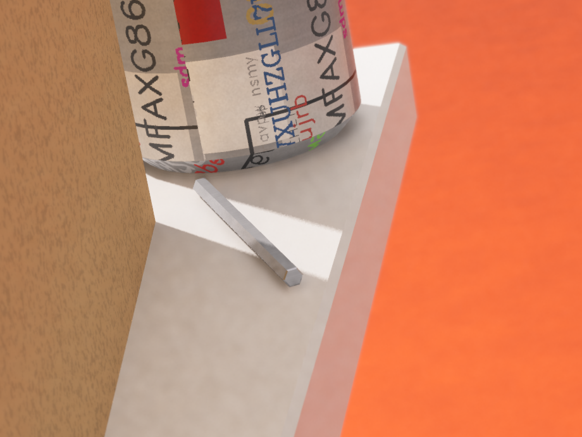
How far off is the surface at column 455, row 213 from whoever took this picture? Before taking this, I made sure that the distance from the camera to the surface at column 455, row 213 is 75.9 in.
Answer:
75.9 in.
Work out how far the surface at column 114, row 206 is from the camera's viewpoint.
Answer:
15.3 in.
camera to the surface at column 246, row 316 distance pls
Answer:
15 in.
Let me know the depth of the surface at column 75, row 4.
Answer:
14.9 in.
